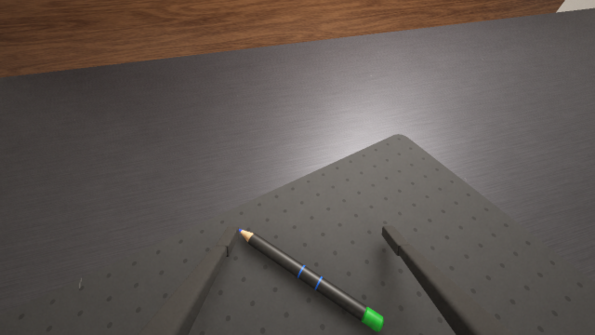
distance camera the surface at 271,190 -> 201 millimeters.
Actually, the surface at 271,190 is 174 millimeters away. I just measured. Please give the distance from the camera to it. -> 174 millimeters.
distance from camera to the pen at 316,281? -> 125 millimeters.
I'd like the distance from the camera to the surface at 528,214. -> 159 millimeters.
